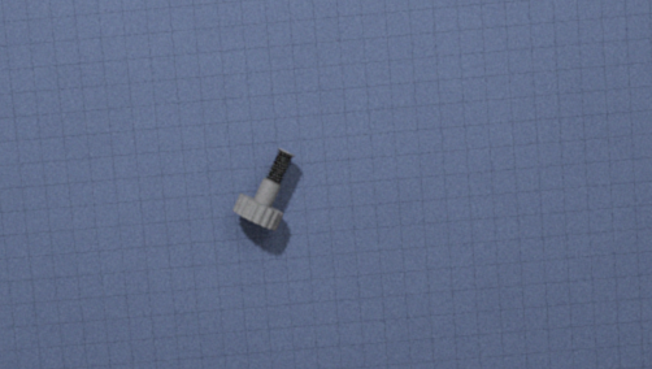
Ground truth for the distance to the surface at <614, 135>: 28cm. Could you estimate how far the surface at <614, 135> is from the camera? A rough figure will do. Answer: 28cm.
